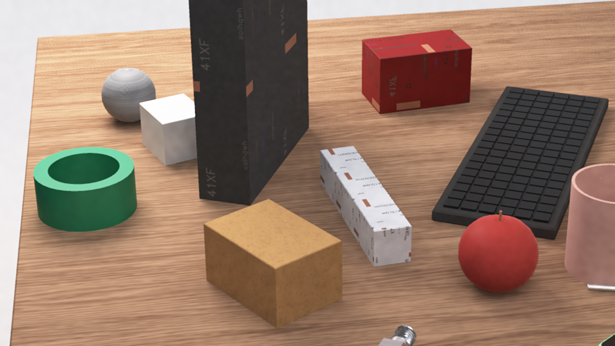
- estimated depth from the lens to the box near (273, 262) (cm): 116.9
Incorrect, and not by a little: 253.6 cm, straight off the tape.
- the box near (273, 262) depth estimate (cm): 253.6
